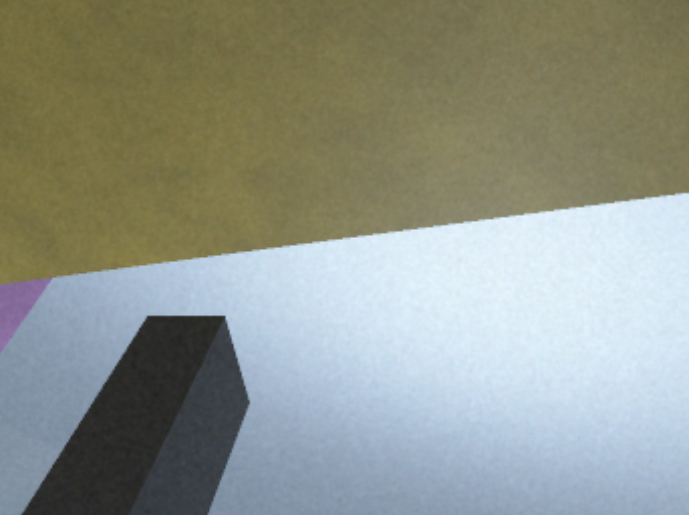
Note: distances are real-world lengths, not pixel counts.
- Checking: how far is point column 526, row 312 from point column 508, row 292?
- 0.104 m
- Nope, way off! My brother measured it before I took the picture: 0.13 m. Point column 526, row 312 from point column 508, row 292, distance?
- 0.13 m
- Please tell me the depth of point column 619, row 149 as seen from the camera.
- 0.363 m
